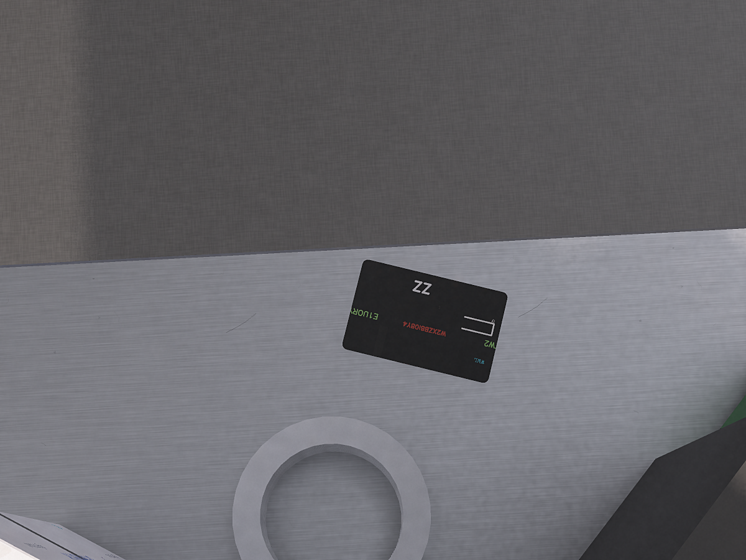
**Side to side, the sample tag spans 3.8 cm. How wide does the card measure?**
5.4 cm

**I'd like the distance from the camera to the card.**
88.2 cm

